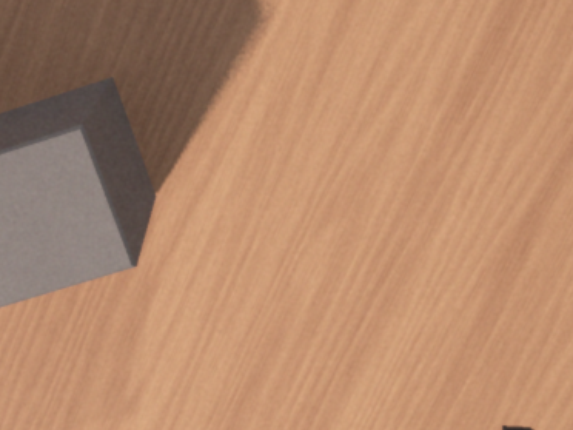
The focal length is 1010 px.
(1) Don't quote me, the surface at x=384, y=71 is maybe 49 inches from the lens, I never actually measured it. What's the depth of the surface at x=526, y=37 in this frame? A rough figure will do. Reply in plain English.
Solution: Somewhere near 10 inches.
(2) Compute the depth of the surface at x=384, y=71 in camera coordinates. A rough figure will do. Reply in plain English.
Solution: Around 10 inches.
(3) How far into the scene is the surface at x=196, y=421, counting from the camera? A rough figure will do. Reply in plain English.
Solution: Somewhere near 11 inches.
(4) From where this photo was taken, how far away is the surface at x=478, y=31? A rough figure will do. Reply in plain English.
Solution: About 10 inches from the camera.
